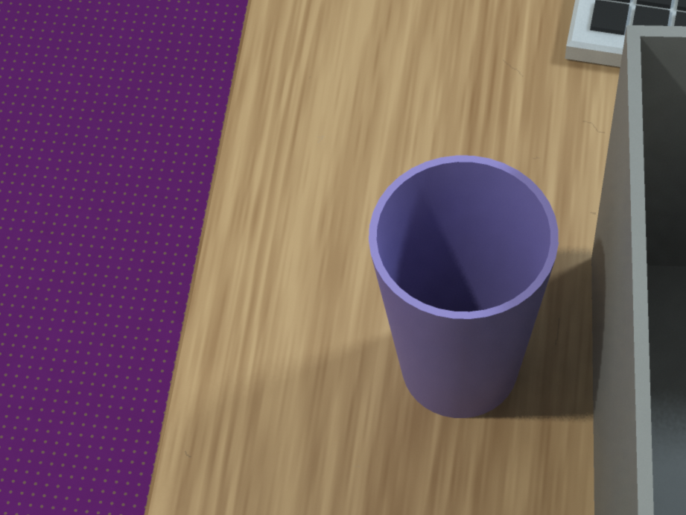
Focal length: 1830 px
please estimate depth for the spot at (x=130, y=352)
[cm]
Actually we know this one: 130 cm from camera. 130 cm
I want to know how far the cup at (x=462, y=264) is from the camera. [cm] 60.2 cm
